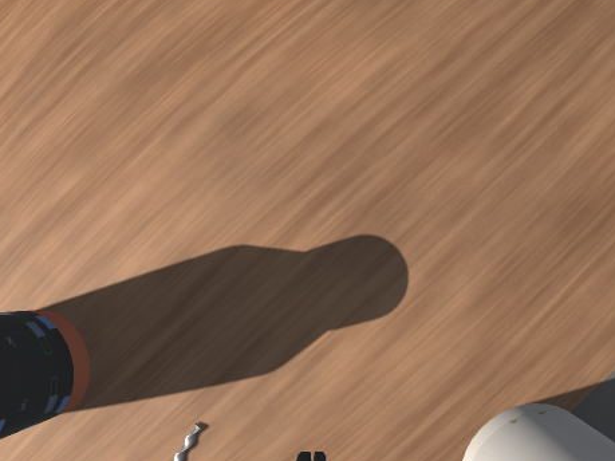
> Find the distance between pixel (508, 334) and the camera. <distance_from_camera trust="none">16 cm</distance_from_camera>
22.2 cm
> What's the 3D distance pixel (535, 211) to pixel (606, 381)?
8.1 cm
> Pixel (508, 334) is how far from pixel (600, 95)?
11.4 cm
